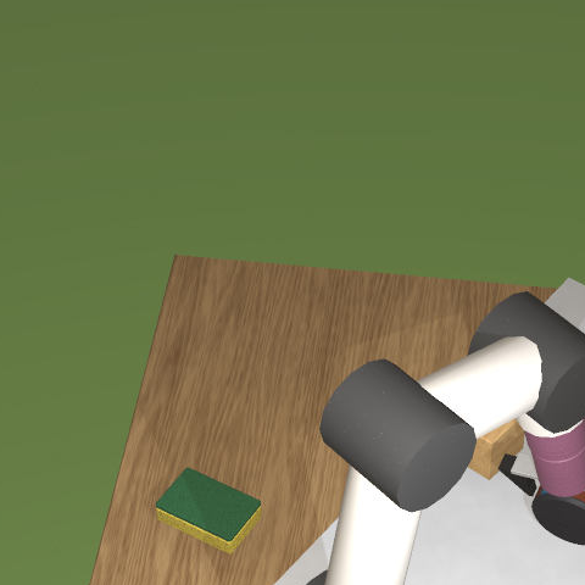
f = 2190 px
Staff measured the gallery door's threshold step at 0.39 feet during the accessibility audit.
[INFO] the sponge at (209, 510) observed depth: 7.5 feet.
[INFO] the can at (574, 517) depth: 7.1 feet.
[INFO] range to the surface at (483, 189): 12.4 feet.
